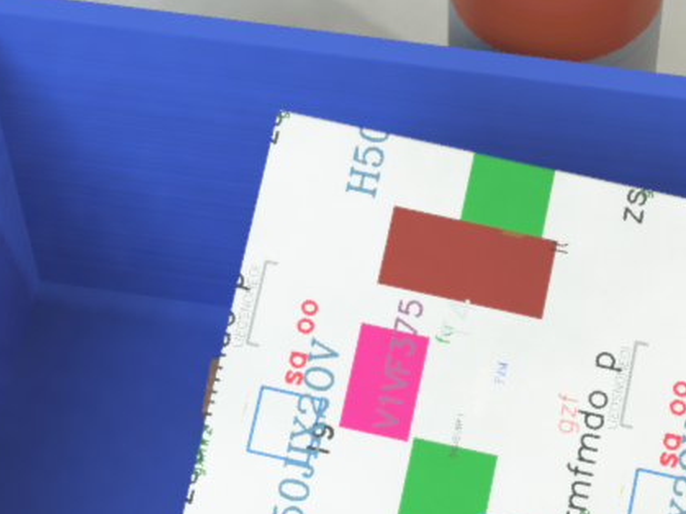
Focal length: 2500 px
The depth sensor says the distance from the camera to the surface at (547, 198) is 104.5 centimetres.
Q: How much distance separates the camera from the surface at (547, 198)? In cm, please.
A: 104.5 cm.
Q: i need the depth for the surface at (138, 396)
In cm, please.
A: 132.9 cm.
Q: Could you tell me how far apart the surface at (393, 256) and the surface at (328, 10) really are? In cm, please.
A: 46.9 cm.
